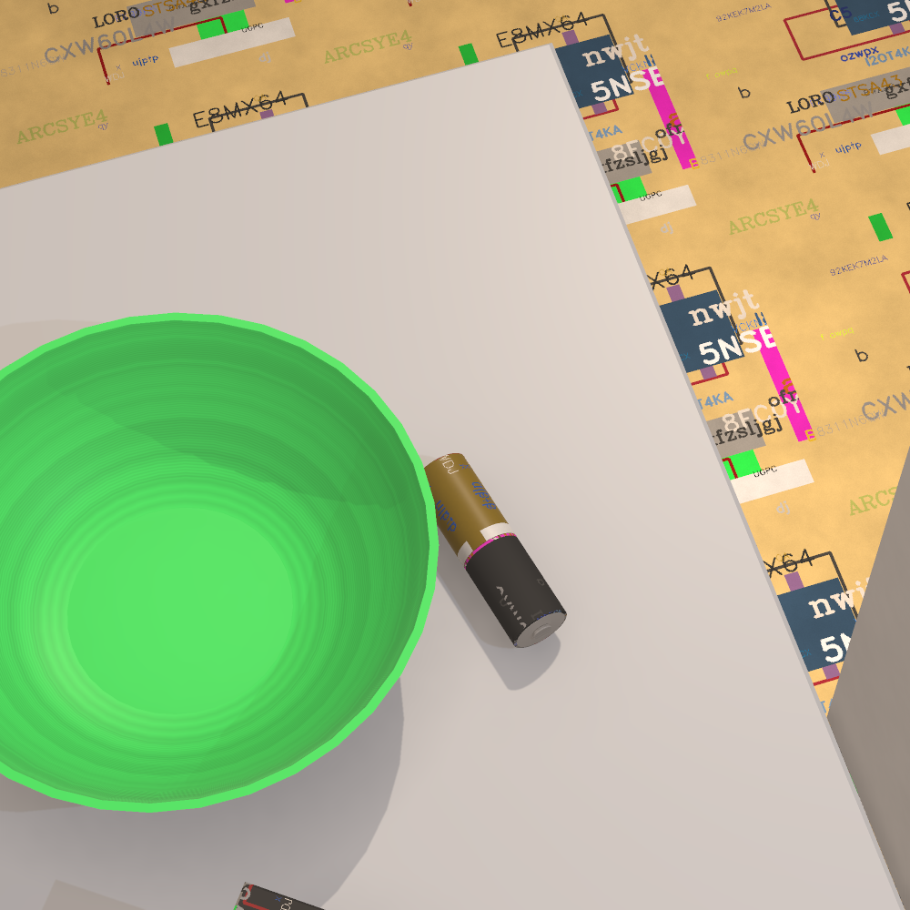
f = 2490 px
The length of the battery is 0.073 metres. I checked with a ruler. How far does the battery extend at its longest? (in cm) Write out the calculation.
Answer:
Real size = 7.3 cm (as stated)
No estimate is needed, so the answer is 7.3 cm.
